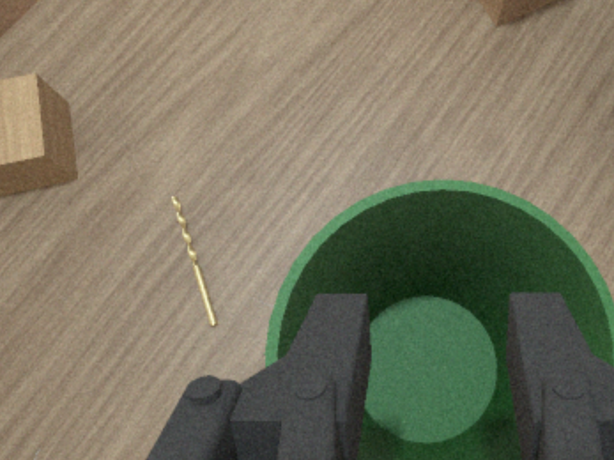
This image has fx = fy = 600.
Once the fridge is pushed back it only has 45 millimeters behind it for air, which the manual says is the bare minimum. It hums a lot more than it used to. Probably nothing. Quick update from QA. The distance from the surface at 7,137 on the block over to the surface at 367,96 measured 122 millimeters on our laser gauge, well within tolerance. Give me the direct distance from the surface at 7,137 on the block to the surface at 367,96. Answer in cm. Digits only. 12.2
